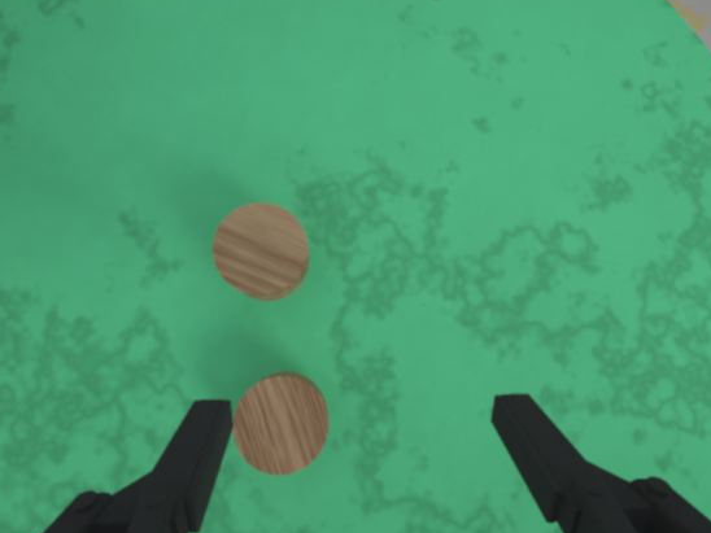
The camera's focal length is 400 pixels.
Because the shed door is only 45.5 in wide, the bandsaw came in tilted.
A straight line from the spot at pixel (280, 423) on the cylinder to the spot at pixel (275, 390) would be 0.5 in long.
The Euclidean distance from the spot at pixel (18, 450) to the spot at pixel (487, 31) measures 12 in.
